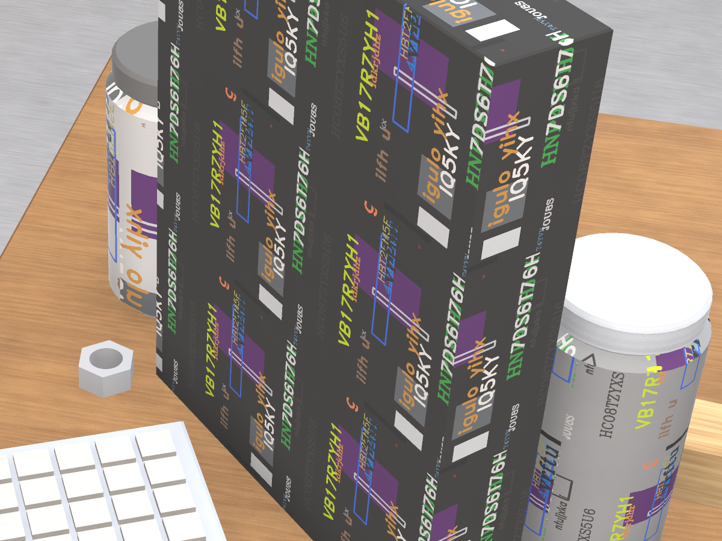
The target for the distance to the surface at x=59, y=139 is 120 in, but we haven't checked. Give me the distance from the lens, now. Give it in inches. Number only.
90.1
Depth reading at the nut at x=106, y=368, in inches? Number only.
34.1
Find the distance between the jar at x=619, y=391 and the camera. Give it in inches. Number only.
27.5
